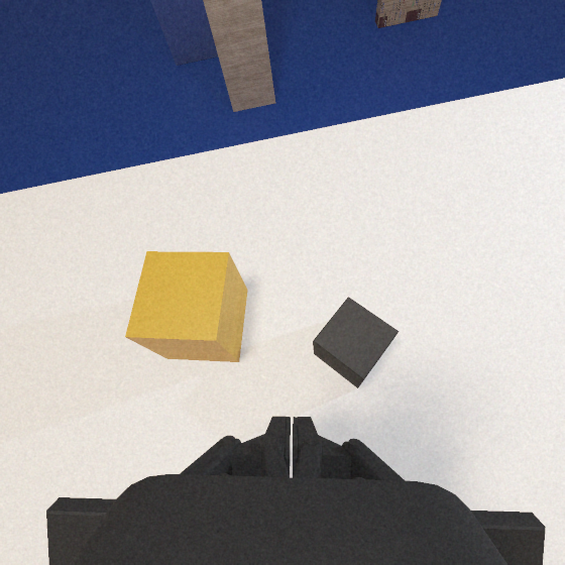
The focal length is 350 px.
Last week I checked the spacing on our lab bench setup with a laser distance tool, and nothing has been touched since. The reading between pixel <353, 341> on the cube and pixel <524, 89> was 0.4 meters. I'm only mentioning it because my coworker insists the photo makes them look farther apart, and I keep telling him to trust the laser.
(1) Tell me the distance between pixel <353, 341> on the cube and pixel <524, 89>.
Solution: Straight line: 0.4 meters.
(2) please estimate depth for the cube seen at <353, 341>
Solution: That's 0.278 meters.
